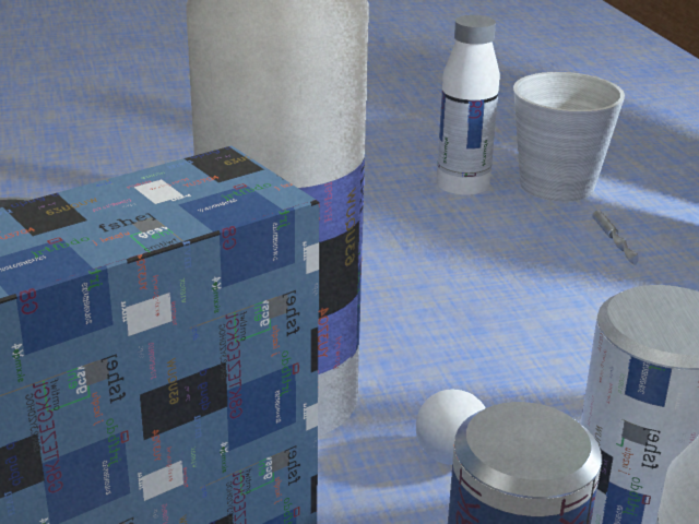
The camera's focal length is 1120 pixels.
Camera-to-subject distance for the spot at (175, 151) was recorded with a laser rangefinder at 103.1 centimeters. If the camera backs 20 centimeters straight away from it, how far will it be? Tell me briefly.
It works out to 123.1 centimeters.
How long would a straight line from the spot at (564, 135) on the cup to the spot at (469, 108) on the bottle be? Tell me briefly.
It comes to 8 centimeters.
